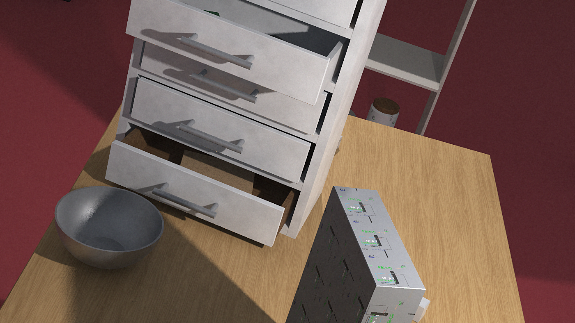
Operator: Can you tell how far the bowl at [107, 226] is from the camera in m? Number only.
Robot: 1.399
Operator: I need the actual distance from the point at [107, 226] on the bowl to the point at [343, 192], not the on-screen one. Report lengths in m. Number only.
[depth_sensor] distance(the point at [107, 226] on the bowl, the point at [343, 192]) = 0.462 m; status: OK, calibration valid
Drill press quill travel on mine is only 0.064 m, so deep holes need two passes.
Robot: 0.462
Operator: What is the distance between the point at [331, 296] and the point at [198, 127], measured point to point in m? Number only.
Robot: 0.491
